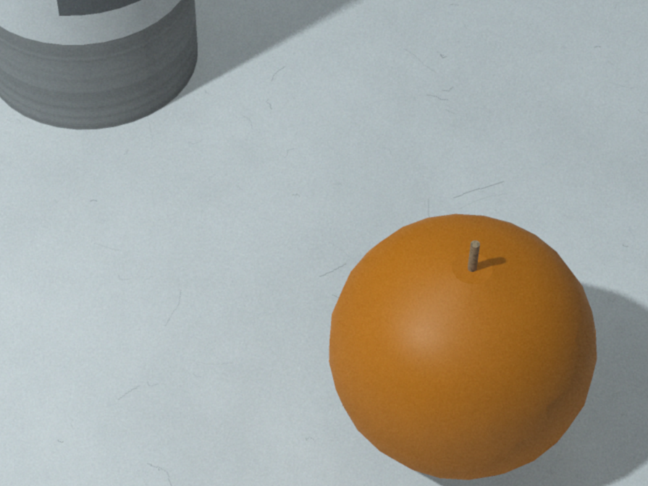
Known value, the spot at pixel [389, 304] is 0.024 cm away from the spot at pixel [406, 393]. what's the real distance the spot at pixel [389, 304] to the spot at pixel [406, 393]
That 0.024 cm doesn't fit this picture. I'd estimate 0.024 m.
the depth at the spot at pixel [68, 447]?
Roughly 0.482 m.
